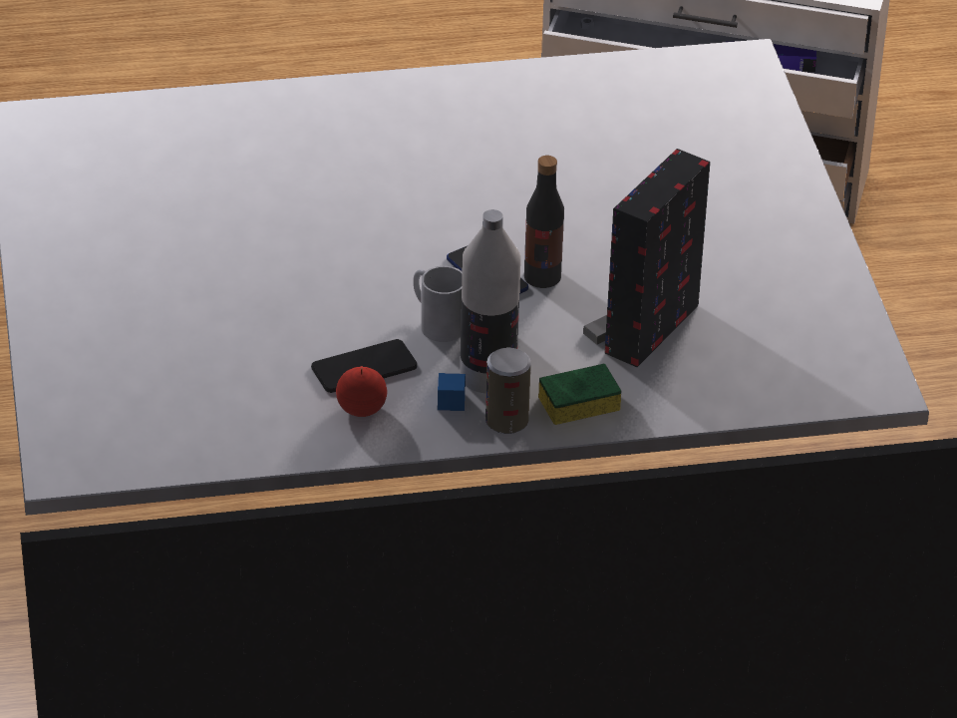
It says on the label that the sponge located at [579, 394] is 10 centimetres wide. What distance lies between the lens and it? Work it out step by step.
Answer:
Real span ≈ 10.0 cm (given)
Endpoints: (574, 370), (585, 417)
Span in the image = √((585 − 574)² + (417 − 370)²) = 48 px
Focal length ≈ 3230 px
Depth = focal length × real span ÷ span in the image = 3230 × 10.0 ÷ 48 = 672.9 cm
